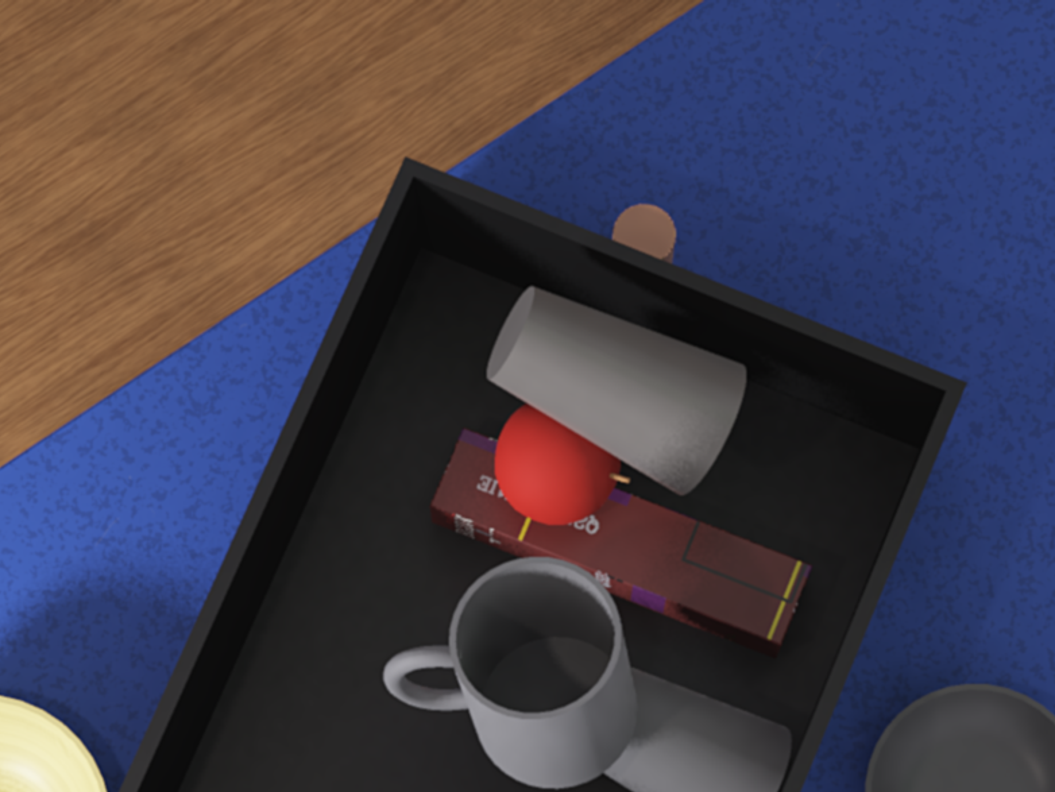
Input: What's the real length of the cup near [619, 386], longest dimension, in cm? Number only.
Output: 12
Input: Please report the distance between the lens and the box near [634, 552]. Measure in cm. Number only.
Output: 171
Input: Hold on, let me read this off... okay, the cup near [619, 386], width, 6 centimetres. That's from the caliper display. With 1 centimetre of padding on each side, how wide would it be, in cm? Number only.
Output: 8
